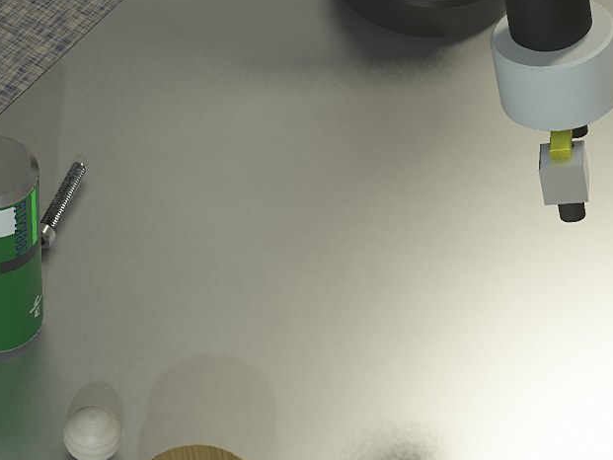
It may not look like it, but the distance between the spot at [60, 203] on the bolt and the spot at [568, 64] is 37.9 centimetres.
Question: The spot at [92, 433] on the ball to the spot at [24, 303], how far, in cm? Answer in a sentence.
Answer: It comes to 9.1 centimetres.

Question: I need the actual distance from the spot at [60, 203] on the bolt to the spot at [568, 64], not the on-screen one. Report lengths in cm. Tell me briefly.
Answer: 37.9 centimetres

